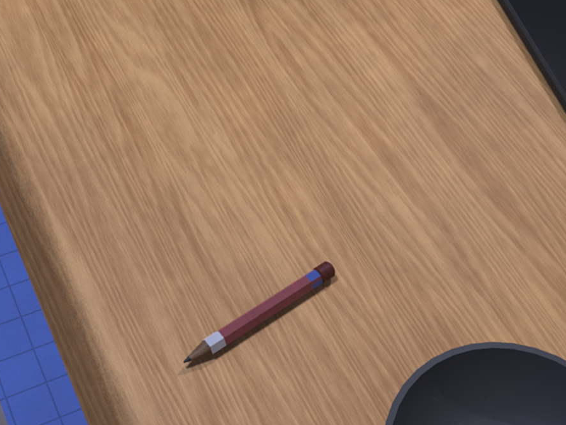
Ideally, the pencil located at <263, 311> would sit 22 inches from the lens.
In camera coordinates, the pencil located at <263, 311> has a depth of 16.8 inches.
